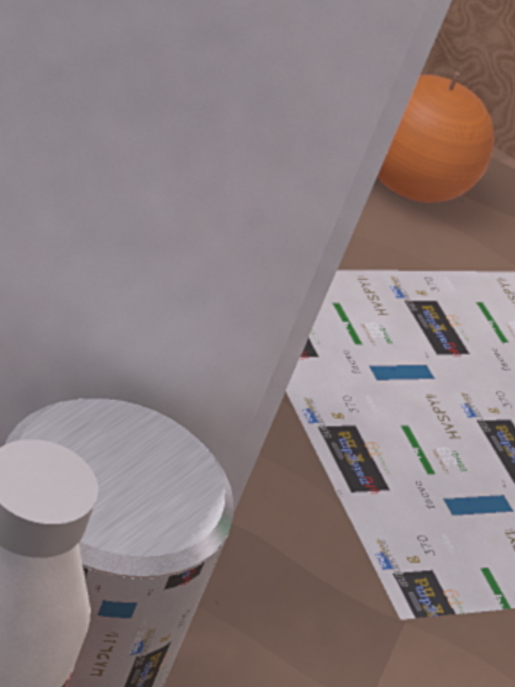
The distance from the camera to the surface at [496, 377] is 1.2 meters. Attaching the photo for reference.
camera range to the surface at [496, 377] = 1.2 meters.
